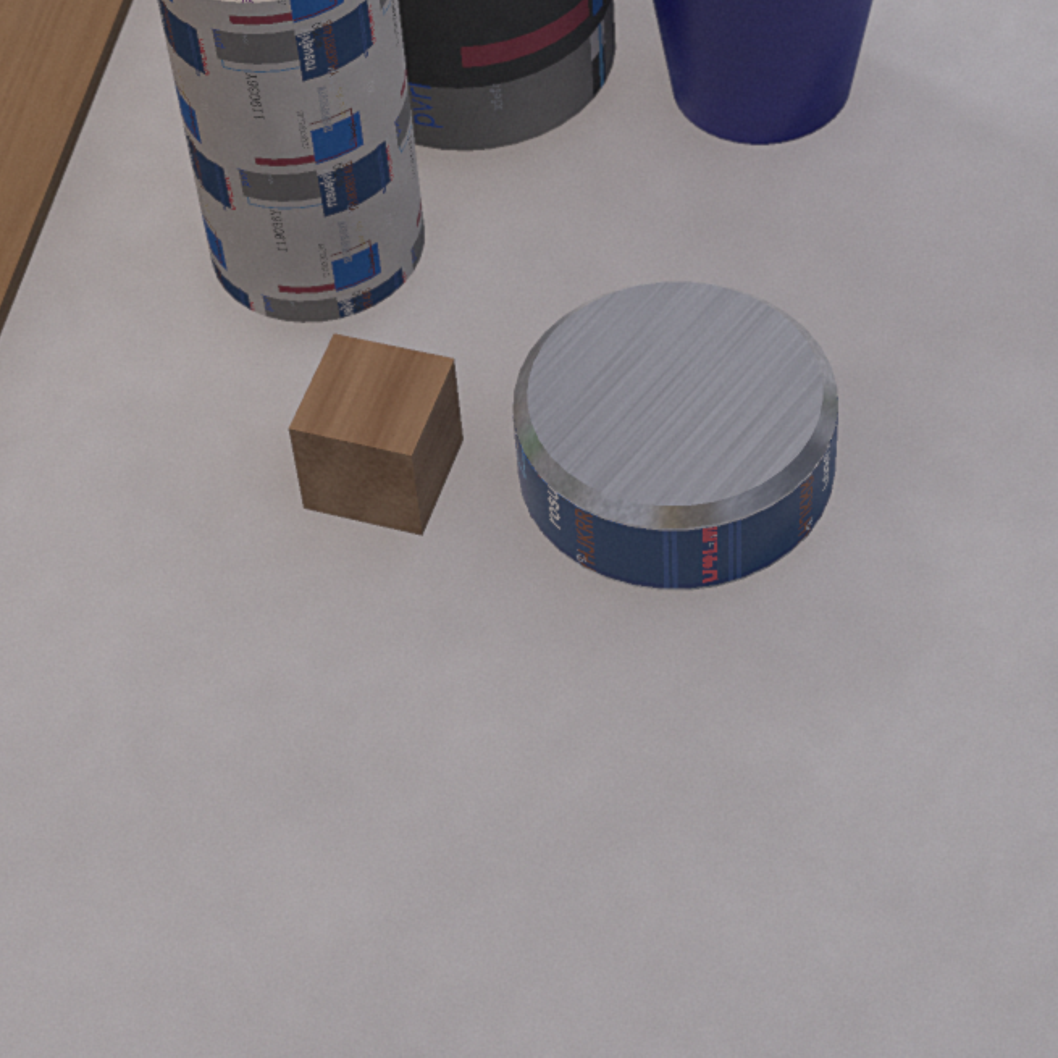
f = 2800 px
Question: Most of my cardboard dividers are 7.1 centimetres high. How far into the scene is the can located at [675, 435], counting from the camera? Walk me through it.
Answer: Physical span ≈ 8.2 cm
Endpoints: (516, 436), (835, 436)
Span in pixels = 835 − 516 = 319 px
Distance = focal length × physical span / span in pixels = 2800 × 8.2 / 319 = 72.0 cm
